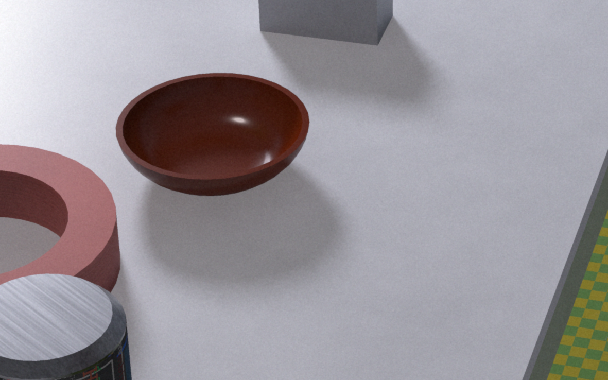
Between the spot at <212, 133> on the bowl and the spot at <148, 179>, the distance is 0.04 meters.
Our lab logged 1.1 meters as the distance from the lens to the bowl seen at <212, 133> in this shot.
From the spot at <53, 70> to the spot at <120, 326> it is 0.378 meters.
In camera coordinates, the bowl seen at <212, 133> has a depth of 1.1 meters.
